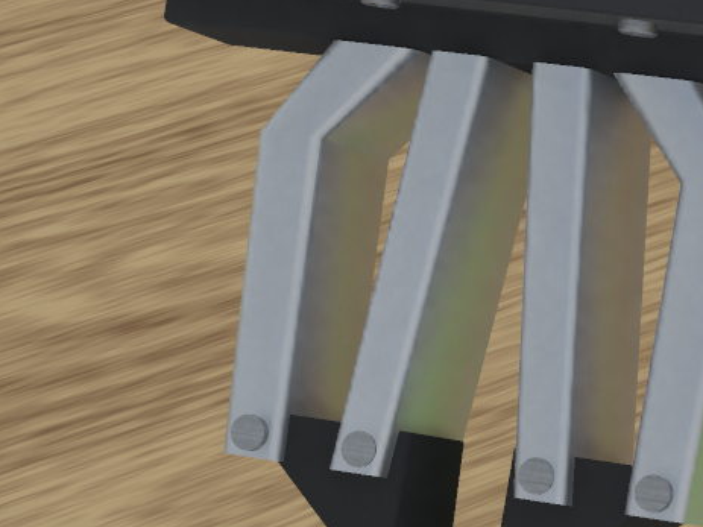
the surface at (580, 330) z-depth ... 533 millimeters
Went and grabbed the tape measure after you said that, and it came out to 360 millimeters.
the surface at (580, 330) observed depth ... 360 millimeters
